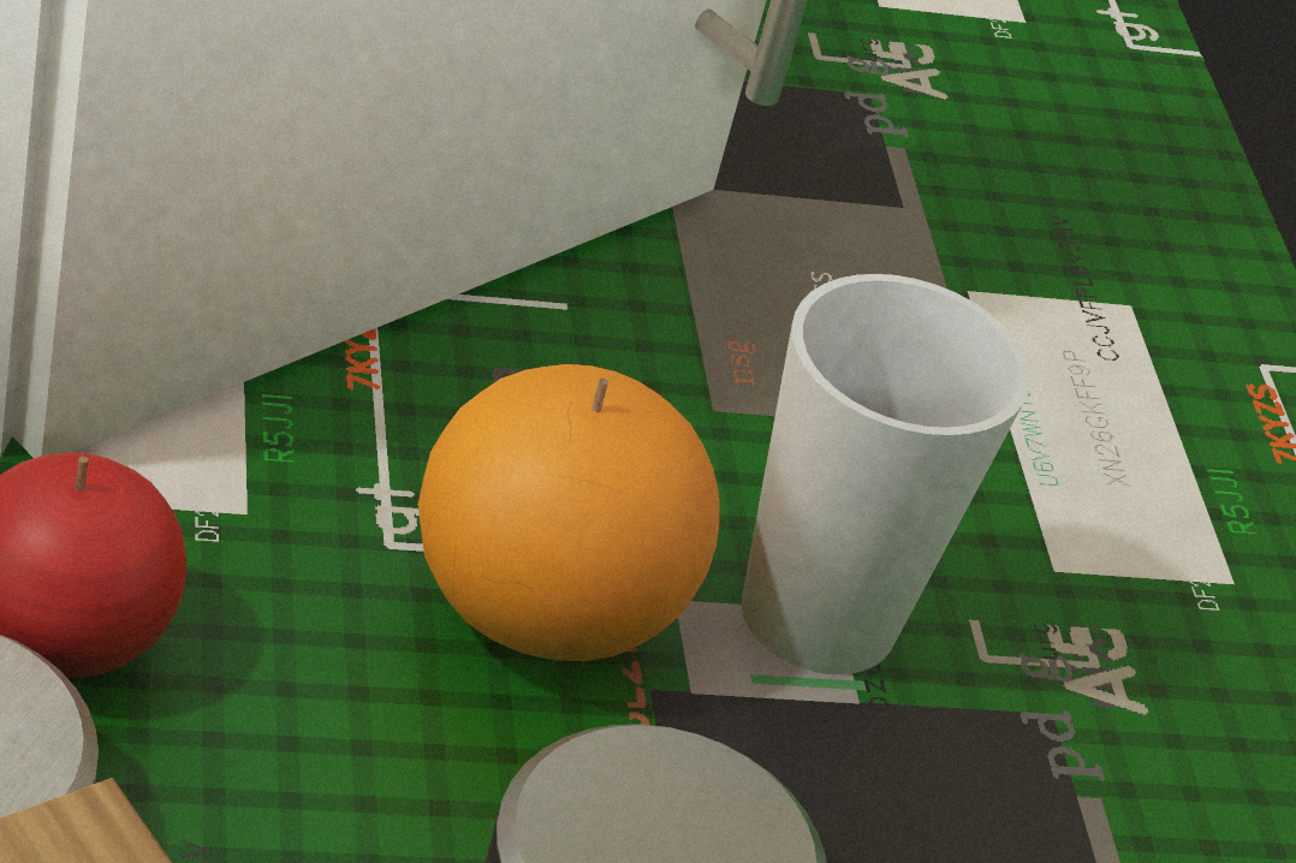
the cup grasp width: 0.06 meters
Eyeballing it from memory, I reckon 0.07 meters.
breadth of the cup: 0.06 meters
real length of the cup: 0.11 meters
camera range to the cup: 0.78 meters
